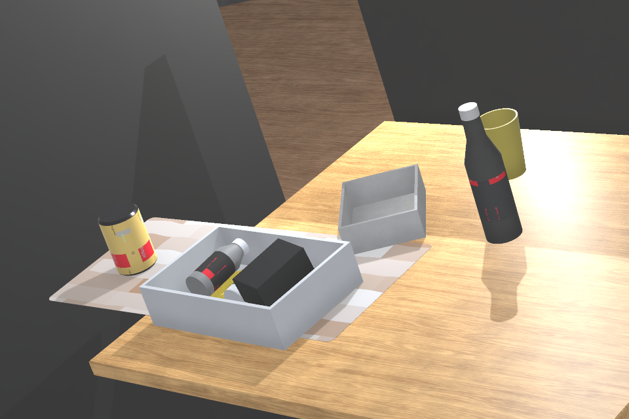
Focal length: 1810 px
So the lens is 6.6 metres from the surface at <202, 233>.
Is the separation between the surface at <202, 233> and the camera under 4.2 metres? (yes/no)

No.

